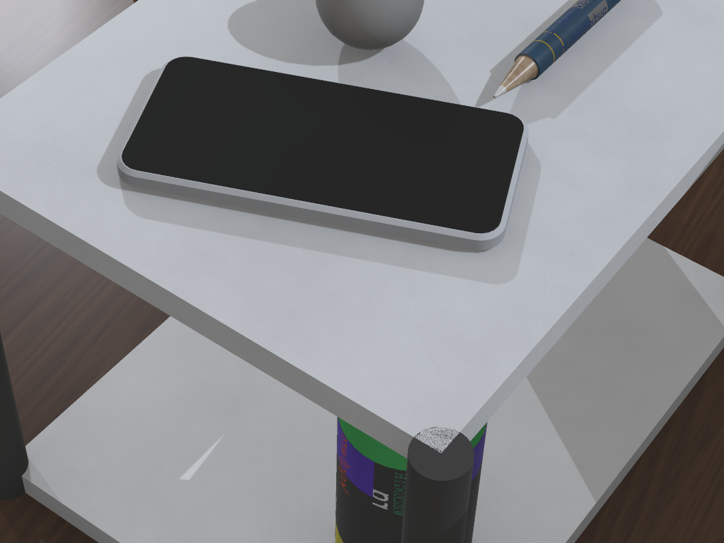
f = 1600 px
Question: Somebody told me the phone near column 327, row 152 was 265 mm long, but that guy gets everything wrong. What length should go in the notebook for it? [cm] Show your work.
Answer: Depth ≈ 58.4 cm
Opposite edges: (137, 115), (516, 186)
Size in the image = sqrt((516 - 137)^2 + (186 - 115)^2) = 386 px
Actual size = depth * size in the image / focal length = 58.4 * 386 / 1600 = 14.1 cm
